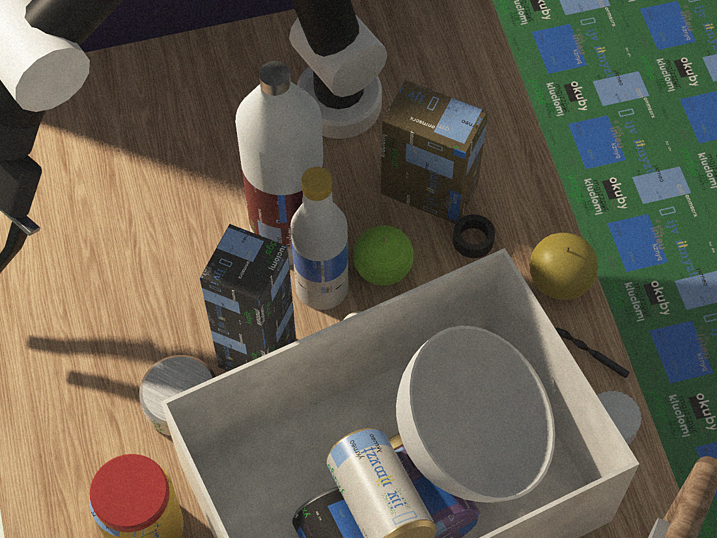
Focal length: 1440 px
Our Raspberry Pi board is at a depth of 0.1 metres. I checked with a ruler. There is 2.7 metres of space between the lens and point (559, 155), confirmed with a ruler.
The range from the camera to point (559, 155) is 2.7 metres.
